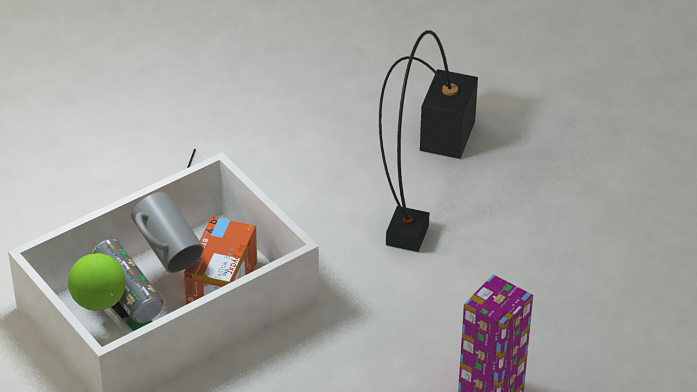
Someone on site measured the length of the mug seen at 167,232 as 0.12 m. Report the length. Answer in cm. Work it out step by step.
Actual size ≈ 12.0 cm (from the question)
So the length is 12.0 cm.
